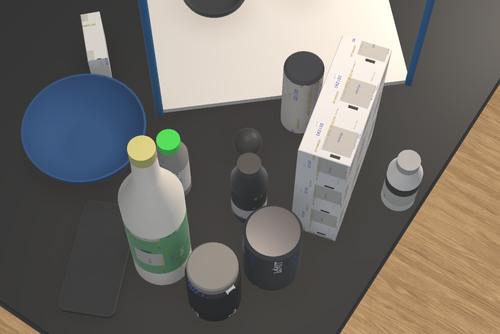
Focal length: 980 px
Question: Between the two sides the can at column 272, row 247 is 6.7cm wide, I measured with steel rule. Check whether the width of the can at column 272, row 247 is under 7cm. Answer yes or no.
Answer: Yes.

